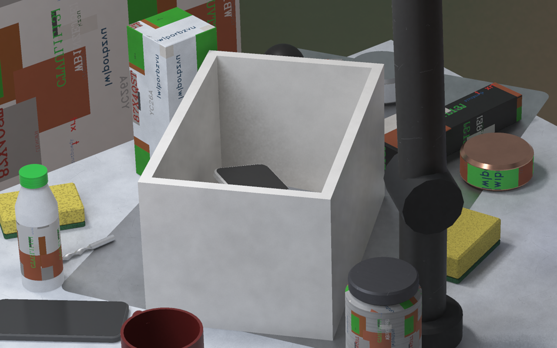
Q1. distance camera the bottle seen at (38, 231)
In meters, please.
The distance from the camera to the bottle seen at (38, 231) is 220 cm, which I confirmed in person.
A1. 2.2 m.

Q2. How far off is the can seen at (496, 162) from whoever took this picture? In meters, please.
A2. 2.37 m.

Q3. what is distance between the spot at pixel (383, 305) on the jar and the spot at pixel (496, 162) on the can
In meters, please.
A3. 0.41 m.

